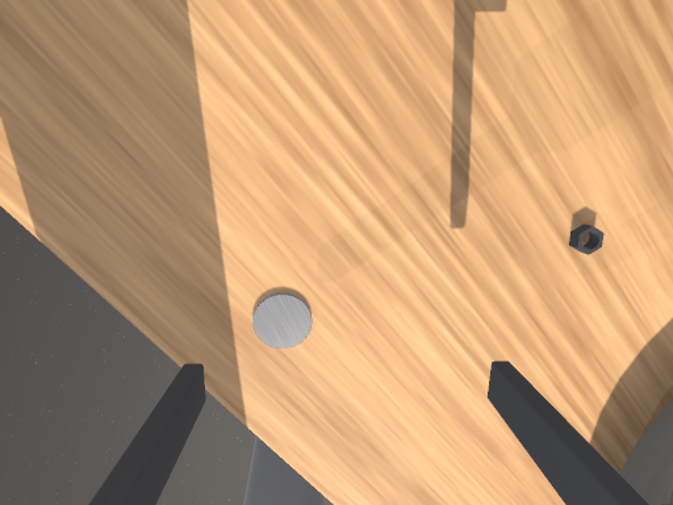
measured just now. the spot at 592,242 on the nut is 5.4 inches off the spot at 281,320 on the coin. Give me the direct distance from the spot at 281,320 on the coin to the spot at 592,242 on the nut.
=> 5.4 inches
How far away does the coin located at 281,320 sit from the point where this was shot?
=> 6.2 inches
